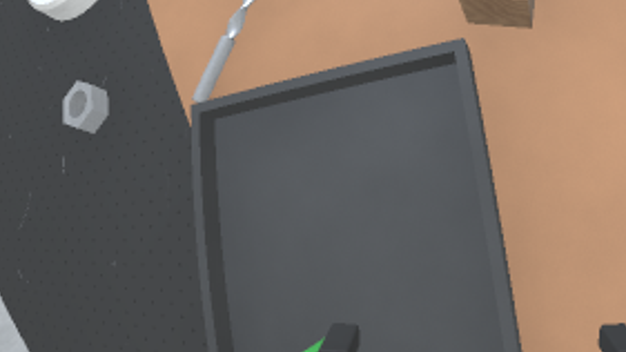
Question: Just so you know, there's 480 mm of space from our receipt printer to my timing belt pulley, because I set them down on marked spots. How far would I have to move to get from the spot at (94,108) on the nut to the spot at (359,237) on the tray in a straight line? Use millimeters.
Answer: Measured in 3D, the distance from the spot at (94,108) on the nut to the spot at (359,237) on the tray is 172 mm.

